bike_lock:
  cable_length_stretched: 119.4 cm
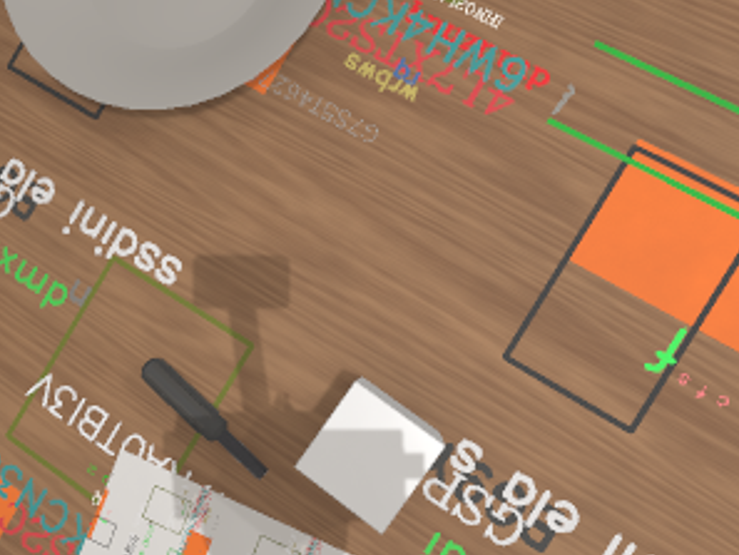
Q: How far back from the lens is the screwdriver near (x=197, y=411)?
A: 36 cm
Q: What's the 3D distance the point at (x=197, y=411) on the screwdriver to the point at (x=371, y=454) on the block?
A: 11.7 cm
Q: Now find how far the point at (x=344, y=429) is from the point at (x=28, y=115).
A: 31.2 cm
